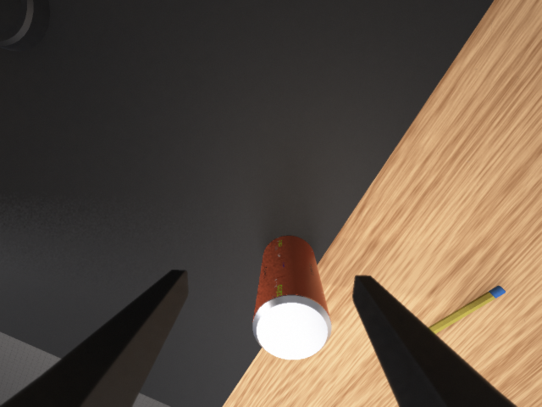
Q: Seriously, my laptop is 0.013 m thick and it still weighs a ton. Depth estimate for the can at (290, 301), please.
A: about 0.194 m
